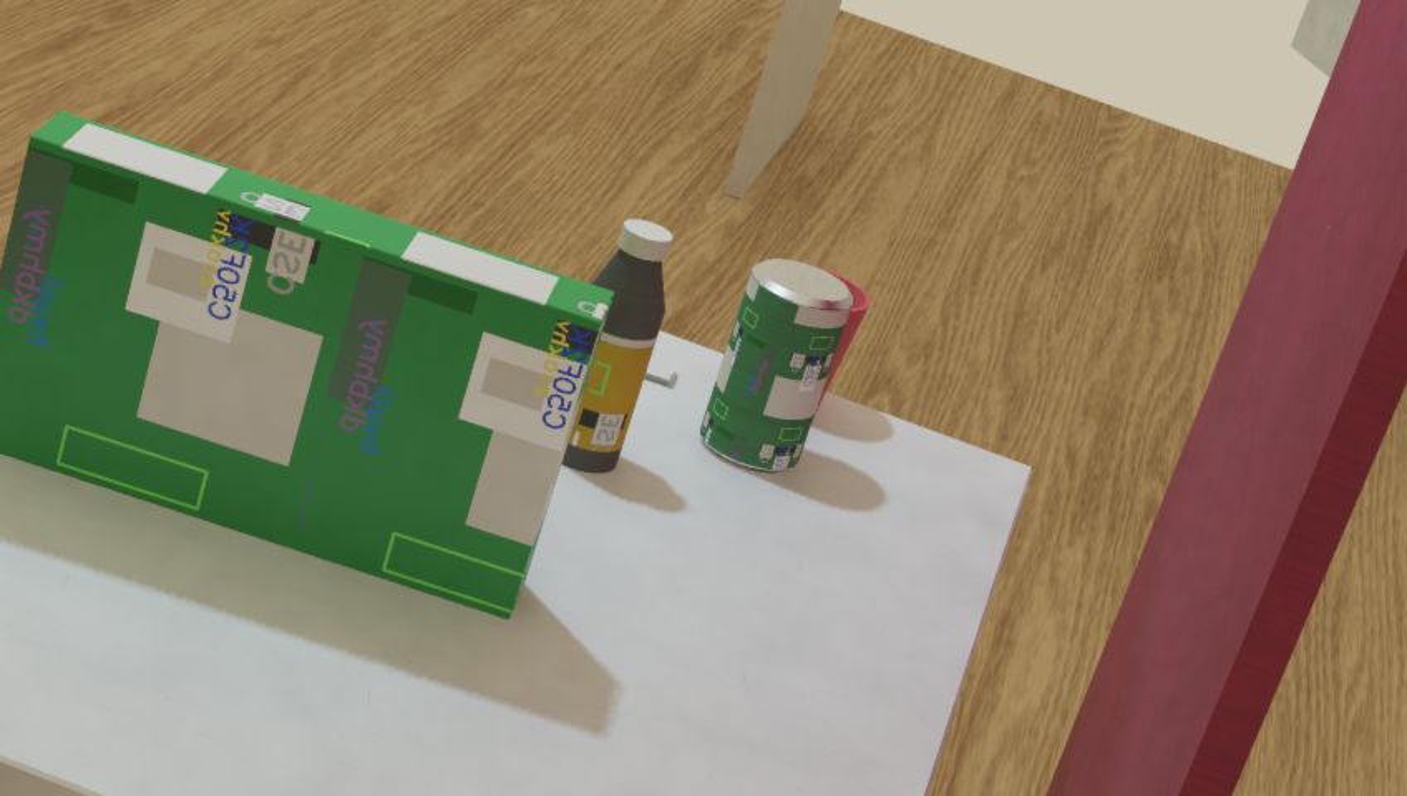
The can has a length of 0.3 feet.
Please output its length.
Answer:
0.3 feet
